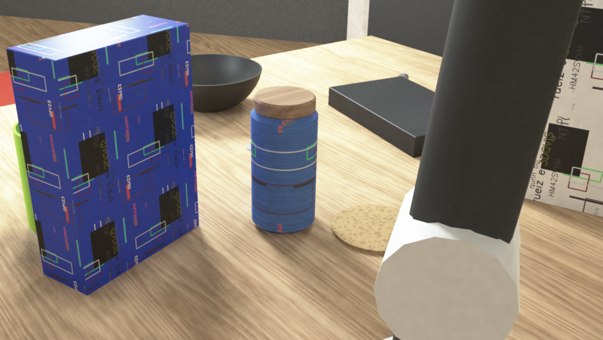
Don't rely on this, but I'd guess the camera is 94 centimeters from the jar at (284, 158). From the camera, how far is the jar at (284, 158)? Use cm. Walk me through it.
Physical size: about 6.8 cm
Endpoints: (251, 160), (316, 160)
Size in the image = 316 - 251 = 65 px
Focal length: about 690 px
Depth = focal length * physical size / size in the image = 690 * 6.8 / 65 = 72.2 cm
